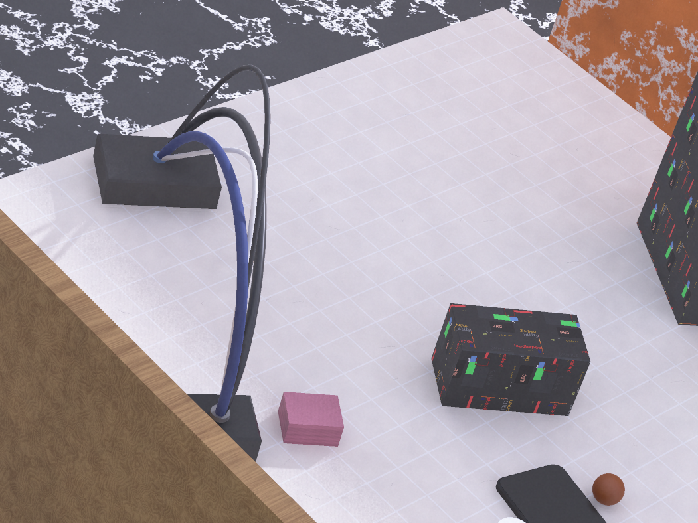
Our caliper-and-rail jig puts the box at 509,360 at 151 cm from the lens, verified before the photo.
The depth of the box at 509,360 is 151 cm.
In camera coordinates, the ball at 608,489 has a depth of 148 cm.
